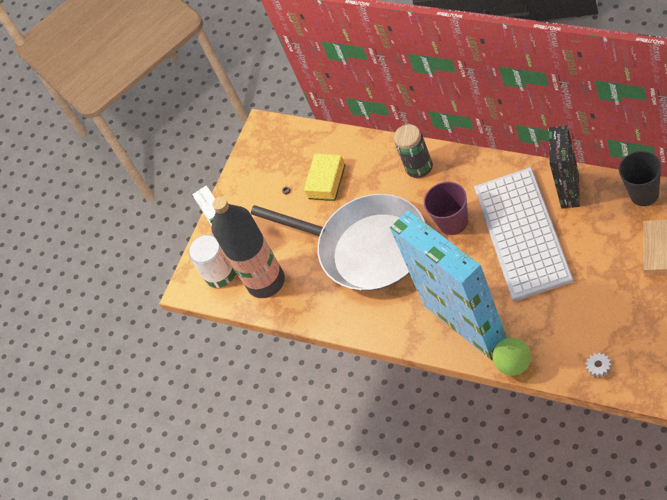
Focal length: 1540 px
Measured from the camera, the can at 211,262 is 3.28 m away.
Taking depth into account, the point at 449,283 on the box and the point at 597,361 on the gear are 0.35 m apart.
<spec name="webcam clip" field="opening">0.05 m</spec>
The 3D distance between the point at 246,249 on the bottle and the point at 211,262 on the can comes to 0.14 m.
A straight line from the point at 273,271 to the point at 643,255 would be 0.77 m long.
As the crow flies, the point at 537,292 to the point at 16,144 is 2.3 m.
